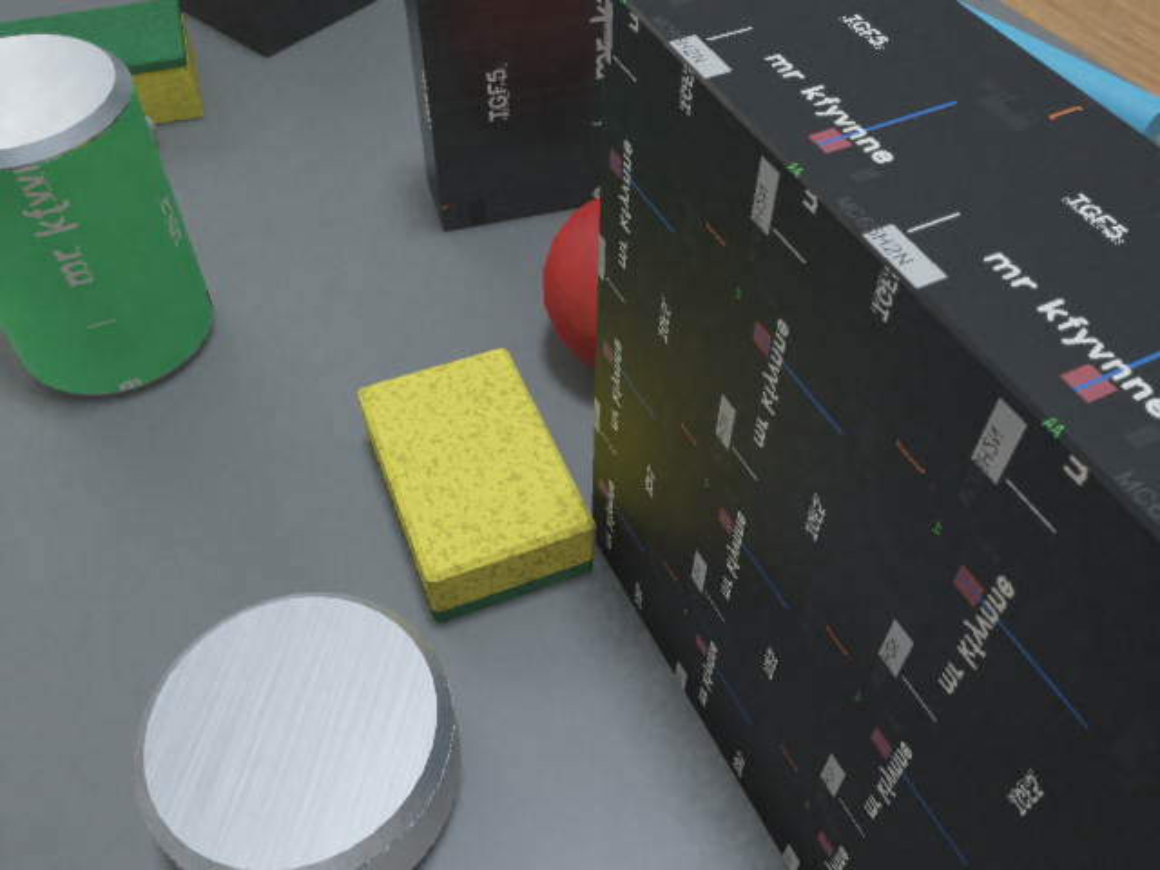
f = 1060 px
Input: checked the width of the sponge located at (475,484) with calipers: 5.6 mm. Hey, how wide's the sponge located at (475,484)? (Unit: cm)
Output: That 5.6 mm doesn't fit this picture. I'd estimate 5.6 centimeters.
